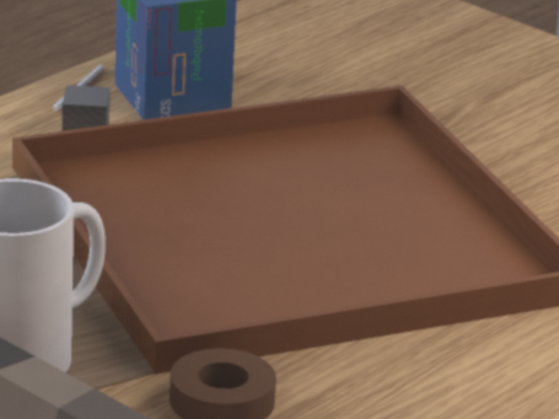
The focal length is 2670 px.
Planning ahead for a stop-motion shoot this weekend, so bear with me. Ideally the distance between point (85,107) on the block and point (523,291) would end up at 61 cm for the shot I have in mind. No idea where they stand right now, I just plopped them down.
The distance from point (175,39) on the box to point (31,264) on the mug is 41 cm.
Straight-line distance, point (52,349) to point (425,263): 30 cm.
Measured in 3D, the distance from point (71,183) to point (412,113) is 28 cm.
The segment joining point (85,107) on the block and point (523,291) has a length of 38 cm.
